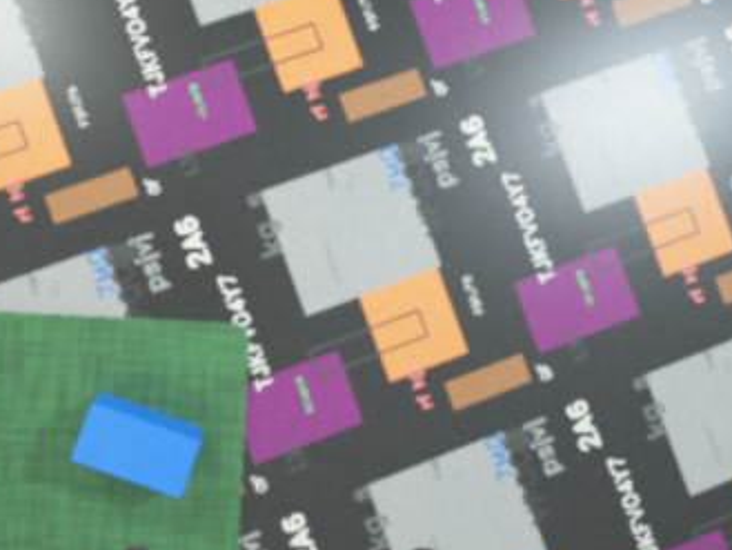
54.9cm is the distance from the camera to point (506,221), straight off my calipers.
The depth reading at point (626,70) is 58cm.
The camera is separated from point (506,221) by 54.9cm.
